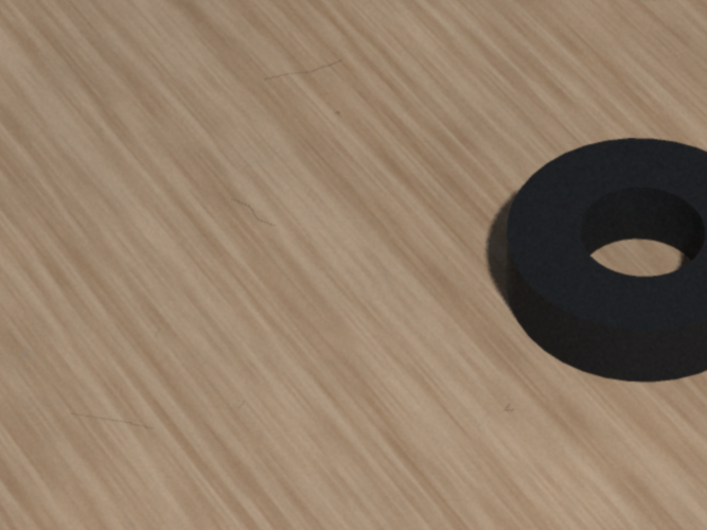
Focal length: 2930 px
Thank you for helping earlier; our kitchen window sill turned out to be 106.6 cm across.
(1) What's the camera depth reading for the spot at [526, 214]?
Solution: 74.8 cm
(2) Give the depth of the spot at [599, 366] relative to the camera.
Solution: 73.1 cm
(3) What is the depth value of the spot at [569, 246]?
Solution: 73.9 cm
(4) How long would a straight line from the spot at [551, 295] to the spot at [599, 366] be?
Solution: 2.2 cm
